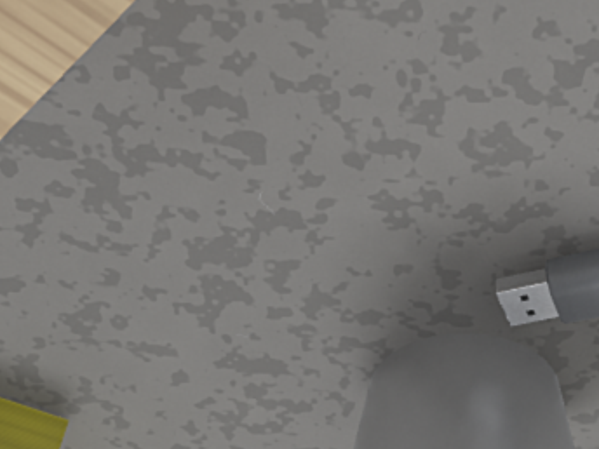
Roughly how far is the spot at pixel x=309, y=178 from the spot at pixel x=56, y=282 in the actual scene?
7 cm

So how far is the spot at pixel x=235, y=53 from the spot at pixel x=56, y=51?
6 cm

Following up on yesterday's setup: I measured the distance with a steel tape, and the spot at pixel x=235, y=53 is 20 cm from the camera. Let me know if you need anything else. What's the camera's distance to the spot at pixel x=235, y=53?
20 cm

